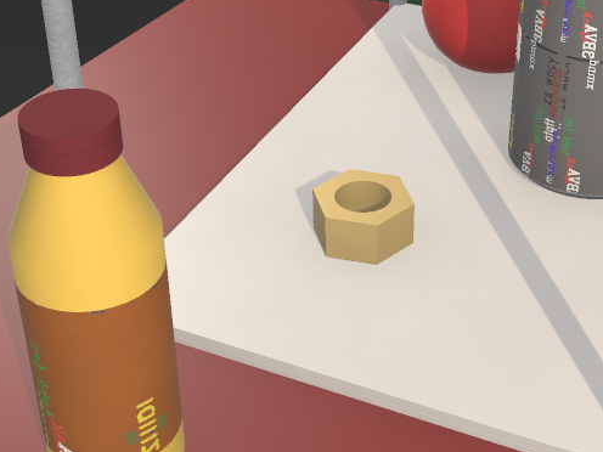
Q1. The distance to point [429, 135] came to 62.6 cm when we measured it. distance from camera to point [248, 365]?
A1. around 50.2 cm

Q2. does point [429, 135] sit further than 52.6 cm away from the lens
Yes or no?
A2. yes

